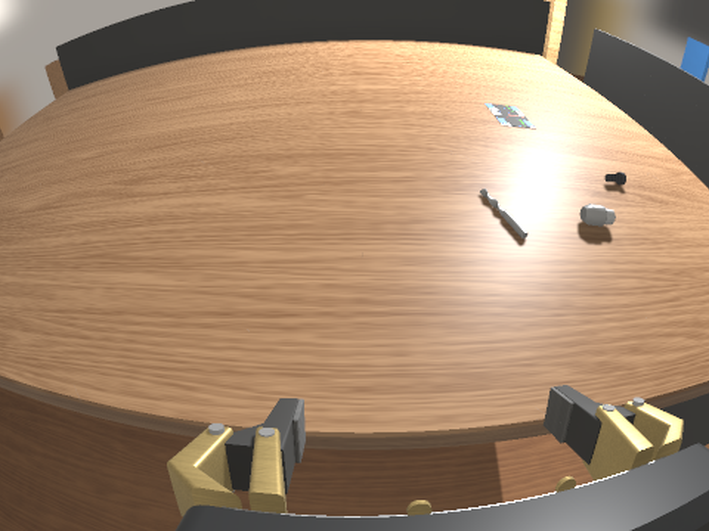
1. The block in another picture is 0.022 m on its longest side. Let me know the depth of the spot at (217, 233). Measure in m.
Roughly 0.292 m.
